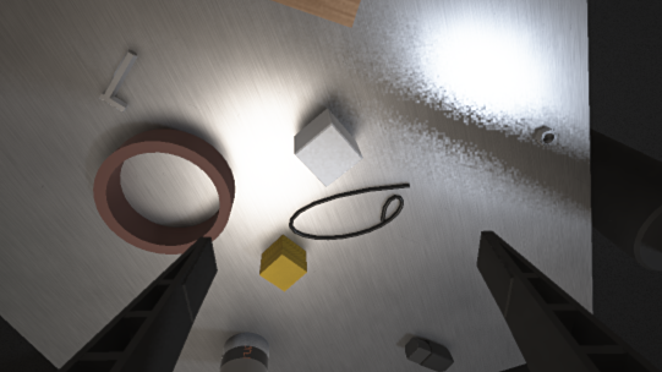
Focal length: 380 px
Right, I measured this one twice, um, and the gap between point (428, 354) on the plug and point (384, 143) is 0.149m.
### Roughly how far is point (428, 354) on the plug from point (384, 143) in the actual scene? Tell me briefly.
Going straight from point (428, 354) on the plug to point (384, 143) covers 0.149m.

